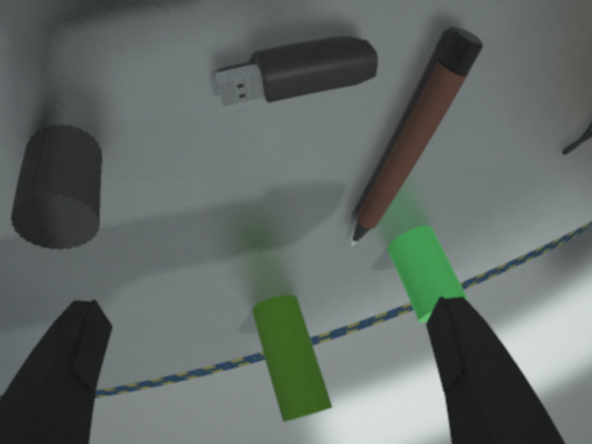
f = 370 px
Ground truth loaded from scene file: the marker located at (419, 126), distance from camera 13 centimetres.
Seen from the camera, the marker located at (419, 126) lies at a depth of 13 centimetres.
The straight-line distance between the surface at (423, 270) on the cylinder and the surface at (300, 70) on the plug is 16.1 centimetres.
